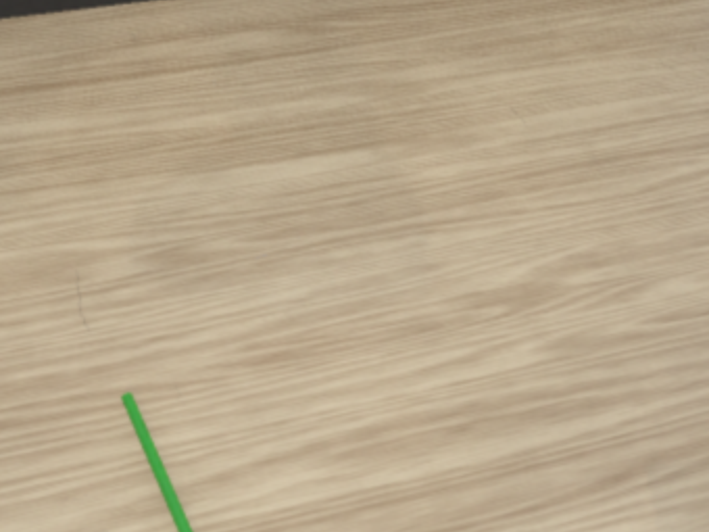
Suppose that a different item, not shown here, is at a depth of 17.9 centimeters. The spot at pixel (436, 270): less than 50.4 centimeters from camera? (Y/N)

Y

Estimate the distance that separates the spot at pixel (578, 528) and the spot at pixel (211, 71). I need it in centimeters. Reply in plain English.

About 32.2 centimeters, straight-line.

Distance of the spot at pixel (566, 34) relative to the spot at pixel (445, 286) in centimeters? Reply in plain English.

Just about 25 centimeters.

